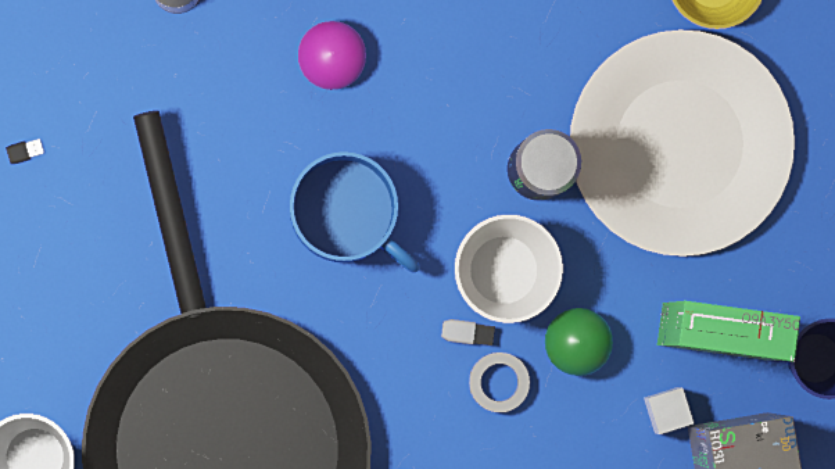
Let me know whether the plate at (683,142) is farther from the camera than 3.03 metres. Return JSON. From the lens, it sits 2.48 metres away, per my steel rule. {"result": false}
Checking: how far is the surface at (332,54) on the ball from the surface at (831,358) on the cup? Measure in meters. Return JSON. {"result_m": 0.38}
